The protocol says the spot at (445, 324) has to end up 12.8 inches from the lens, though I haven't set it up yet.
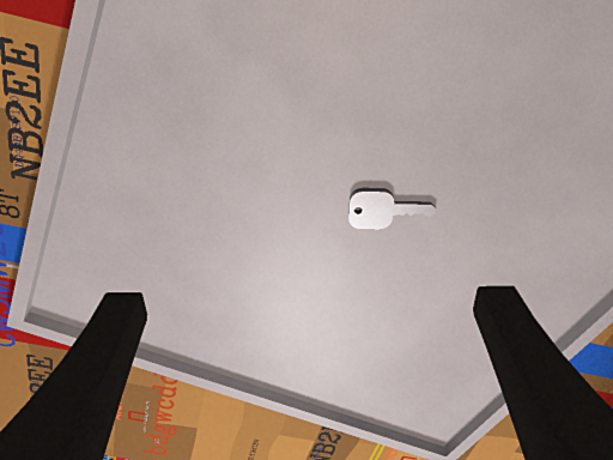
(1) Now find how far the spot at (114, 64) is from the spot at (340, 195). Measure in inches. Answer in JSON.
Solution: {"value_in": 4.4}
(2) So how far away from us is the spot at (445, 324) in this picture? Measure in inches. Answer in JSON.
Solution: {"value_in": 11.3}
